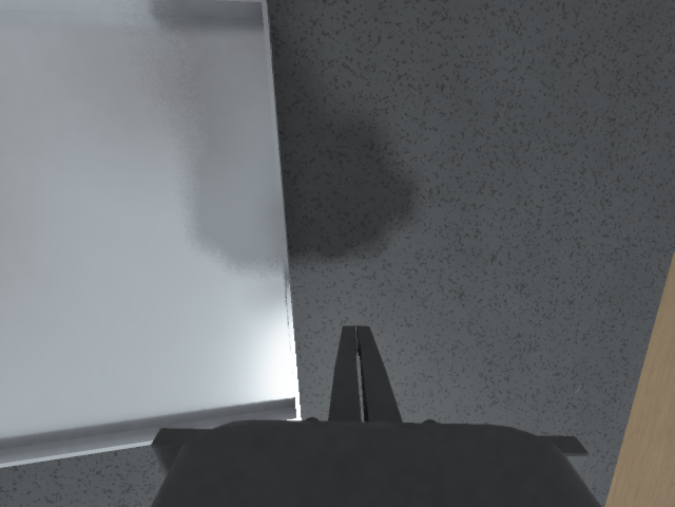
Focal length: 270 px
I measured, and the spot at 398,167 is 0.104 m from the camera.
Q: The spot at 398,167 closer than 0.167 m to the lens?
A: Yes
